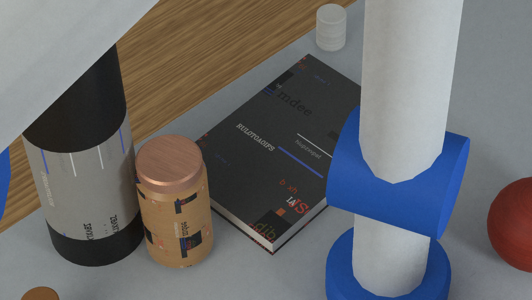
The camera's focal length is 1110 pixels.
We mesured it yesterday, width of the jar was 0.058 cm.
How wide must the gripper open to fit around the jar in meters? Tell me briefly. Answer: About 0.058 m, going by the photo. Is 0.058 cm a typo?
